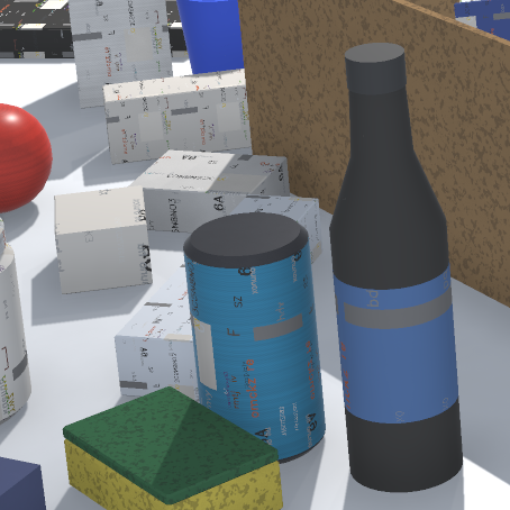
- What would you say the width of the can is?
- 0.06 metres.
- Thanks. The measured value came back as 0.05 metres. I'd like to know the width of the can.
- 0.05 metres.
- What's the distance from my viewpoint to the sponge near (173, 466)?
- 0.99 metres.
